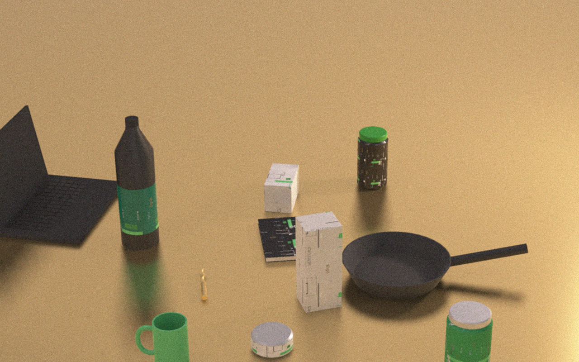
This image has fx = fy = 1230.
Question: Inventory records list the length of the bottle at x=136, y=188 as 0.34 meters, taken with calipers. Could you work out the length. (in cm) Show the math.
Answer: Real size ≈ 34.0 cm (from the question)
There's nothing to calculate: the length is 34.0 cm.
